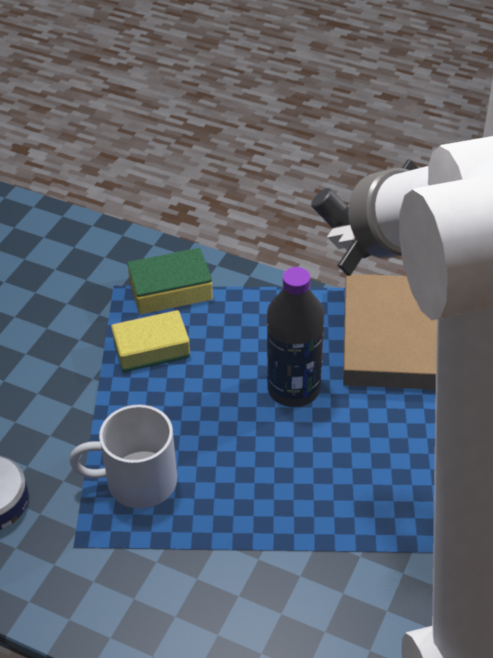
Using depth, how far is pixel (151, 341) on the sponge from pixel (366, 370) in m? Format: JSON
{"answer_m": 0.265}
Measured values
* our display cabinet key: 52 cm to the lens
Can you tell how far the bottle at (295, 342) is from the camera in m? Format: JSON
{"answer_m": 1.266}
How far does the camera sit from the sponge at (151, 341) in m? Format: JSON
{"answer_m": 1.383}
